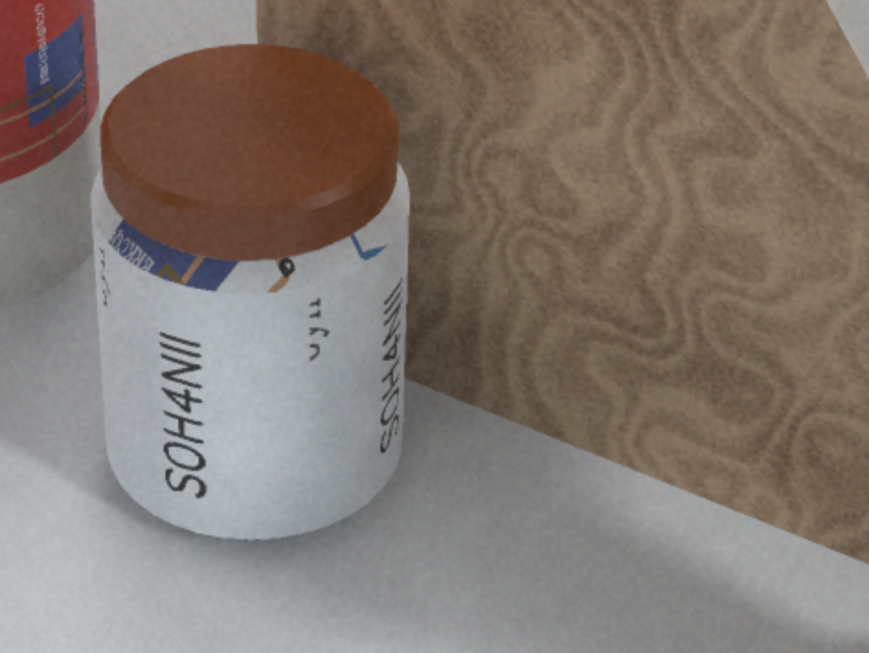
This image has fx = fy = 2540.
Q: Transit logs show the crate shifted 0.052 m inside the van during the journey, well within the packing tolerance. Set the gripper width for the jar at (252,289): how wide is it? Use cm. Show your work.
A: Distance ≈ 56.9 cm
Endpoints: (98, 292), (405, 292)
Size in the image = 405 − 98 = 307 px
Actual size = distance × size in the image / focal length = 56.9 × 307 / 2540 = 6.9 cm
